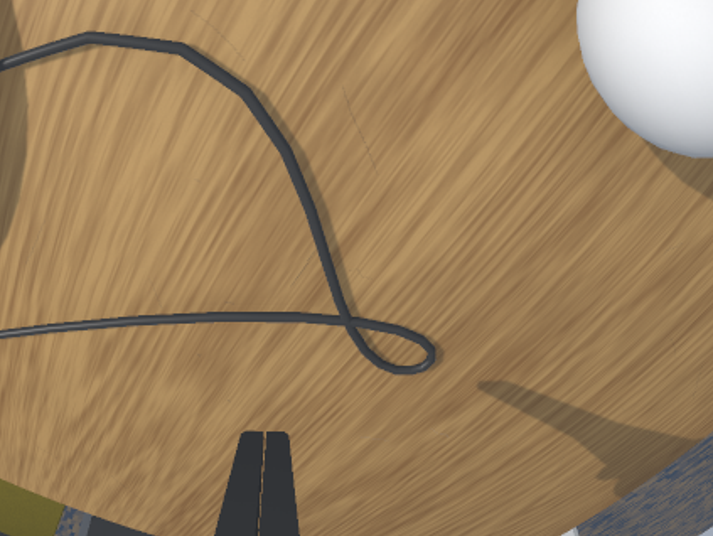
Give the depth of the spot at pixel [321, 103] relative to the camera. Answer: 0.145 m
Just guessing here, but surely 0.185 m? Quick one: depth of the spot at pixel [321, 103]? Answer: 0.145 m
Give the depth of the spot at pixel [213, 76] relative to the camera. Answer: 0.133 m
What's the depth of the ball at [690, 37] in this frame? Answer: 0.083 m
